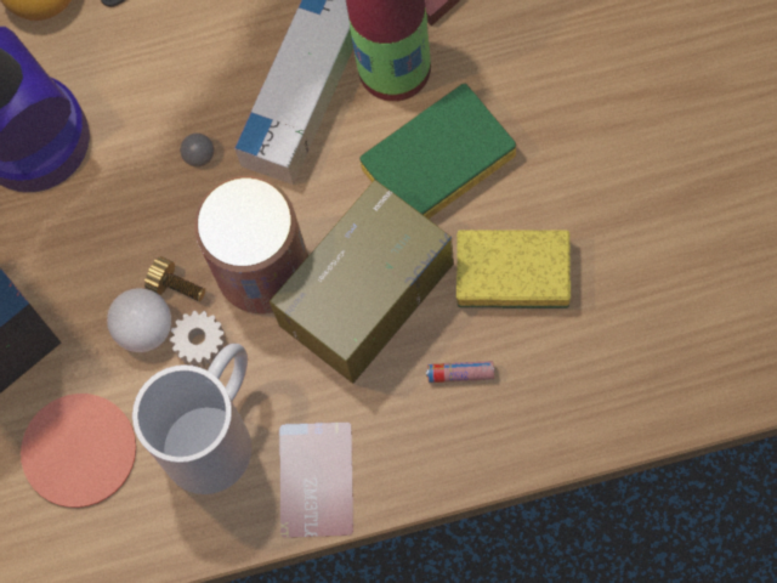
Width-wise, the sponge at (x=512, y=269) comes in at 0.06 m.
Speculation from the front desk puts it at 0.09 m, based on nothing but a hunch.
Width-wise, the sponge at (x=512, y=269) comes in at 0.06 m.
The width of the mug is 0.08 m.
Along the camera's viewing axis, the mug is 1.4 m out.
